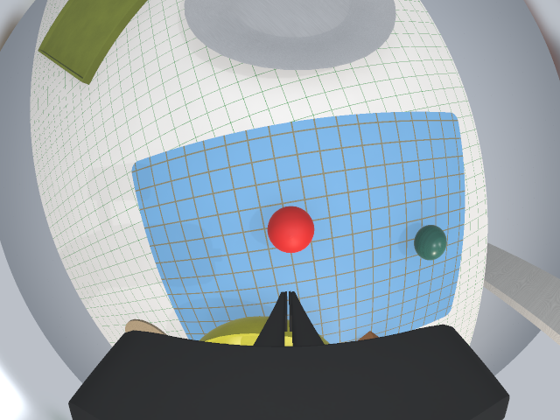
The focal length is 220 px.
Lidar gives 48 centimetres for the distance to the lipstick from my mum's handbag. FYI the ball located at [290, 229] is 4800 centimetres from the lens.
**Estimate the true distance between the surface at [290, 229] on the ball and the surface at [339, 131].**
I get 10.8 centimetres.

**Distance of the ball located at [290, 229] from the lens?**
Roughly 17.7 centimetres. The 4800 centimetres figure must have the wrong number or unit.

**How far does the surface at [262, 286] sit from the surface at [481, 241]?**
The distance is about 32.1 centimetres.

